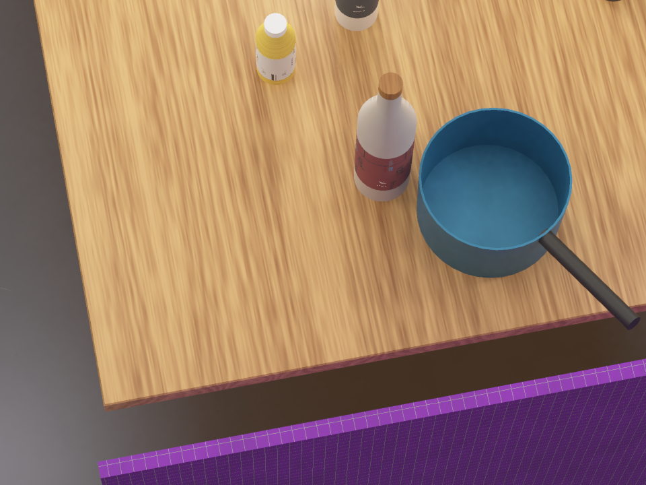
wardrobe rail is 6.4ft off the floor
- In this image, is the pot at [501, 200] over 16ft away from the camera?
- no
